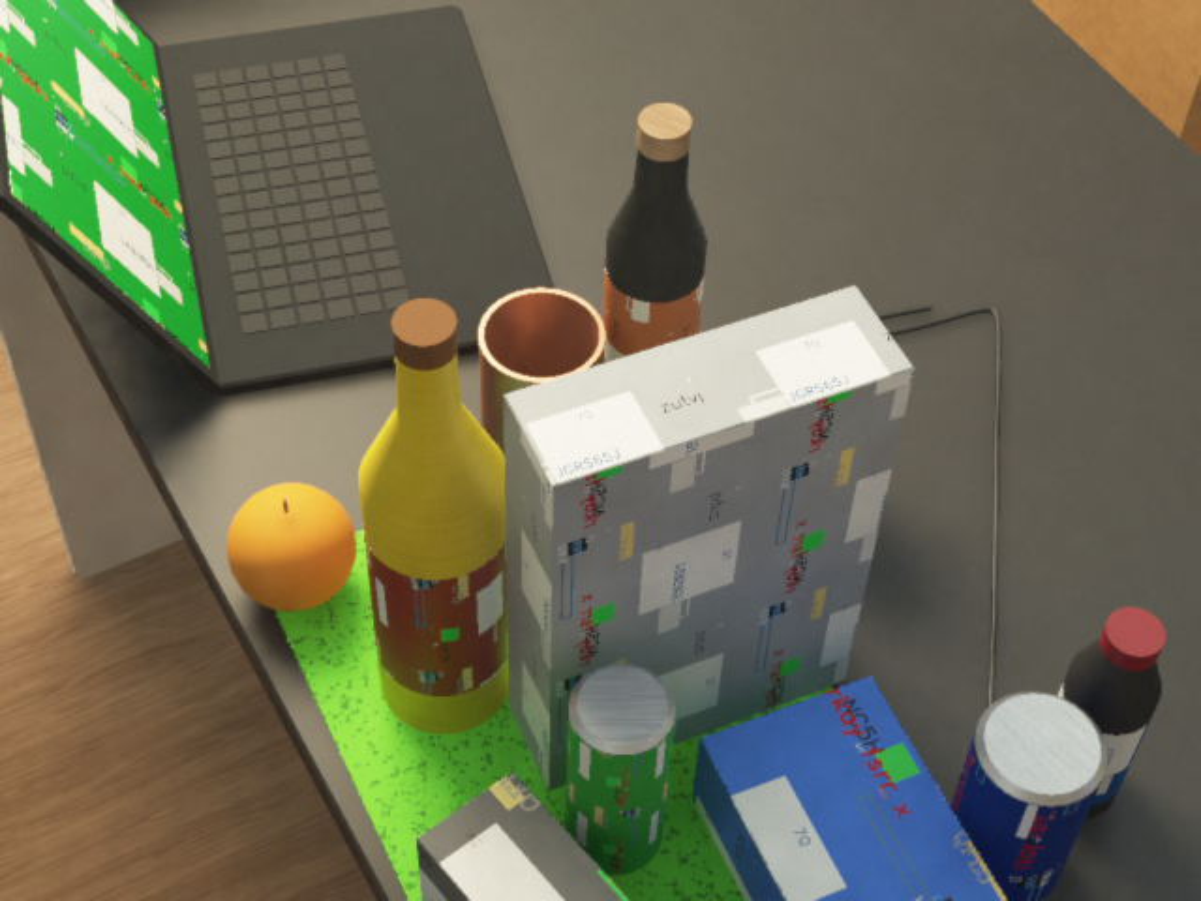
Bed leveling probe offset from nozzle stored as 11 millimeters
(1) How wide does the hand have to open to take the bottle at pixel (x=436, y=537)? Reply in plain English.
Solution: Around 70 millimeters, I'd say.
